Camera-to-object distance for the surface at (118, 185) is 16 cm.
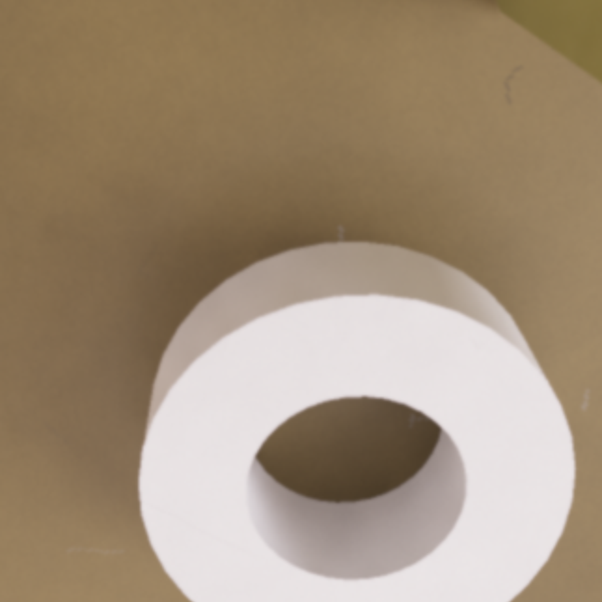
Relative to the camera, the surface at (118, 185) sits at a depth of 16 cm.
